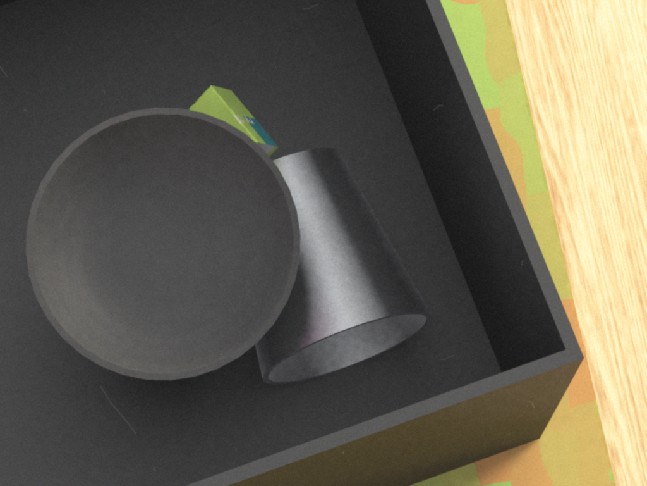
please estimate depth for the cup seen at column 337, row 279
1.3 m
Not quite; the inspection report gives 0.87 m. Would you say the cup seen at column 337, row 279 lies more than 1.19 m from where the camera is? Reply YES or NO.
NO
